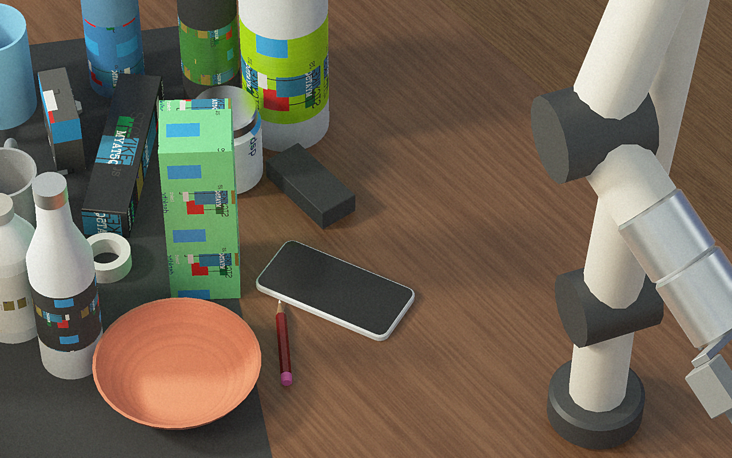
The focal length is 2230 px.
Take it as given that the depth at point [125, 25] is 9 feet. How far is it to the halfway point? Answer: 4.5 feet
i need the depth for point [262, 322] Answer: ~8.4 feet
